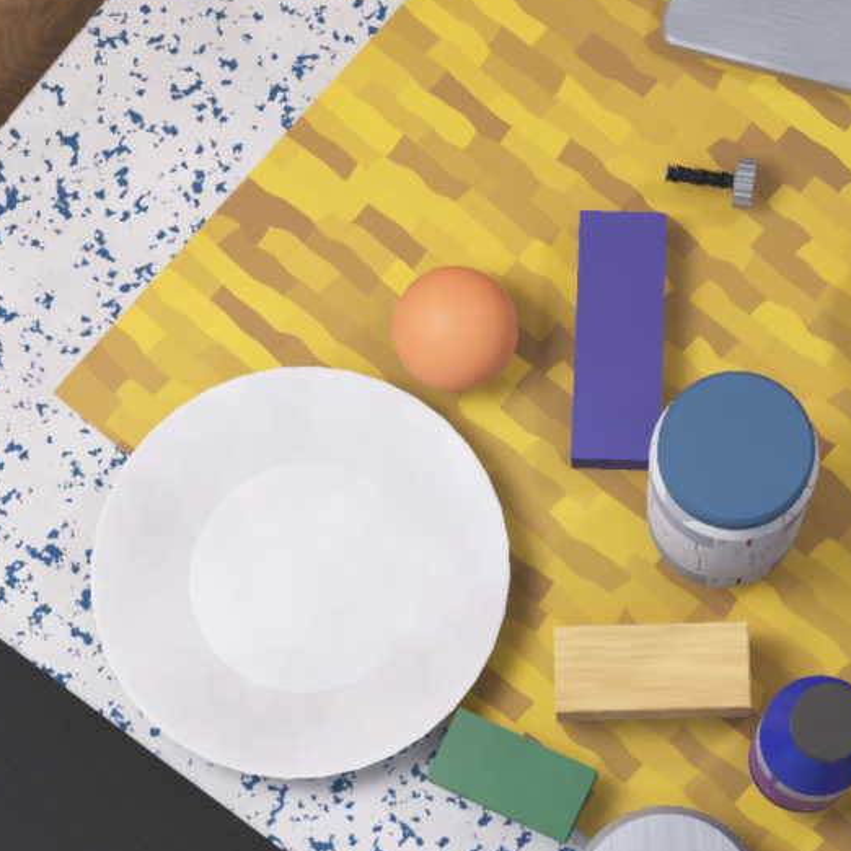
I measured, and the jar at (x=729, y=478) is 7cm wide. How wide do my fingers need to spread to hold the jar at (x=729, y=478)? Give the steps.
True span = 7.0 cm (your figure)
No estimate is needed, so the answer is 7.0 cm.
